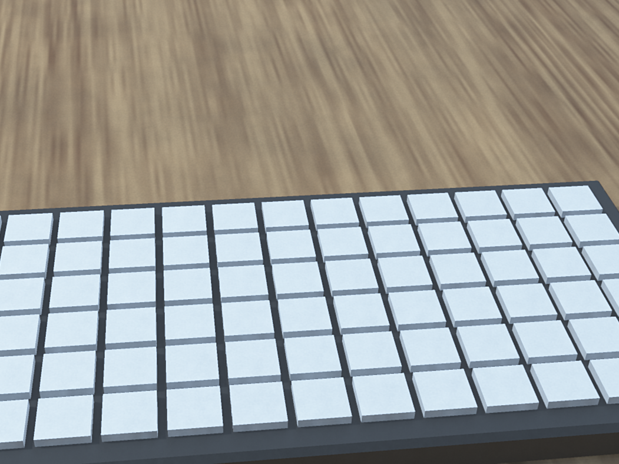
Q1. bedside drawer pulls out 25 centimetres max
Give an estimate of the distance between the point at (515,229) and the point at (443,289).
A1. 4.8 centimetres

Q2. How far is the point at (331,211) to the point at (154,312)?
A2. 8.5 centimetres

